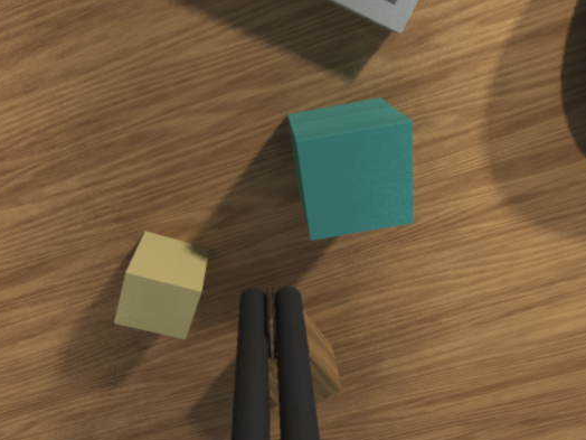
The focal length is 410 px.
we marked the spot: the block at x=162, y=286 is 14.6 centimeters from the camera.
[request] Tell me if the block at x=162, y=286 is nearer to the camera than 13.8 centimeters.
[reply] no
